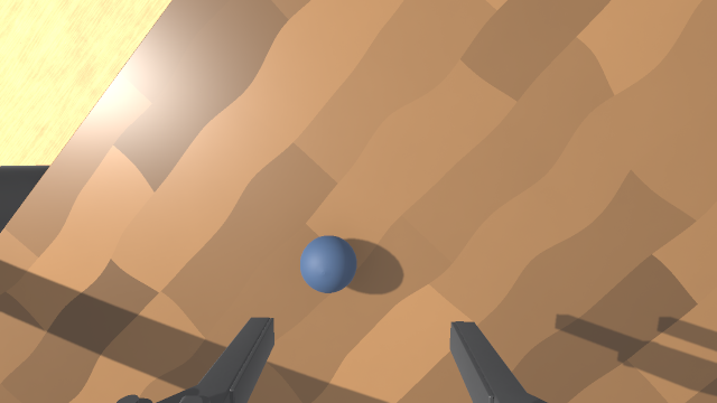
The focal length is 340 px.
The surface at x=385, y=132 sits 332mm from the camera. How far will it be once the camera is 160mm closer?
172mm
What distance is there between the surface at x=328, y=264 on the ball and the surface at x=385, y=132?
138mm
